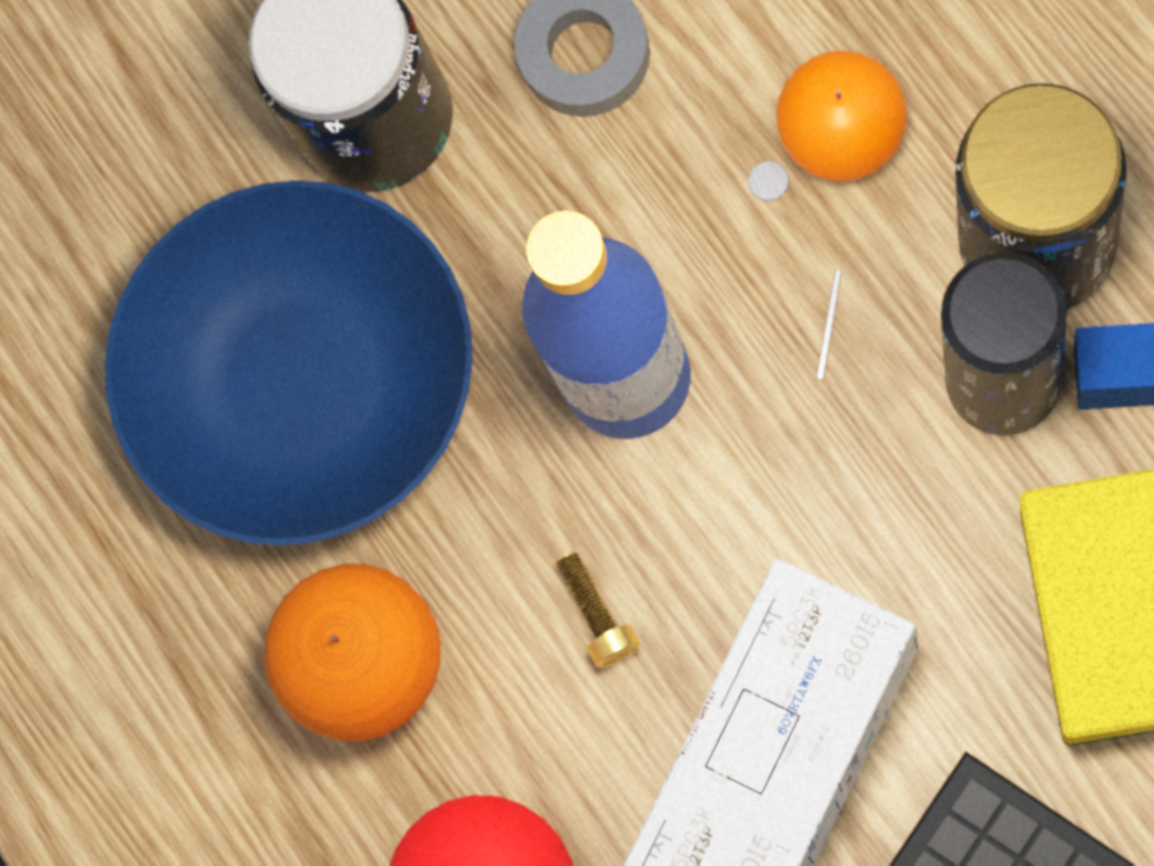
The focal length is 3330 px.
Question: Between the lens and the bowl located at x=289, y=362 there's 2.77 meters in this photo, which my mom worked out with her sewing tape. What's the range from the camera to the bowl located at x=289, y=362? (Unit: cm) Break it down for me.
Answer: Depth ≈ 277.0 cm (as stated)
There's nothing to calculate: the depth is 277.0 cm.
